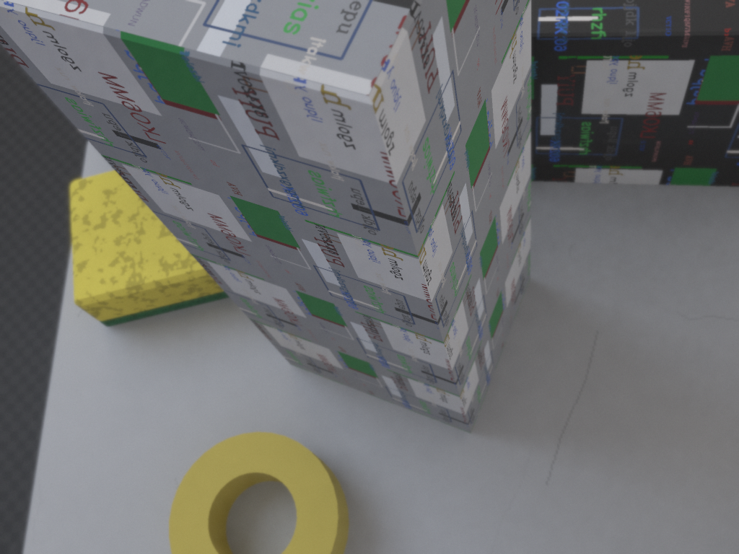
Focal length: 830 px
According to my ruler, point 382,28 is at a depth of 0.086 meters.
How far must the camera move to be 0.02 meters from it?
0.066 meters
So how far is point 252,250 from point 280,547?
about 0.106 meters
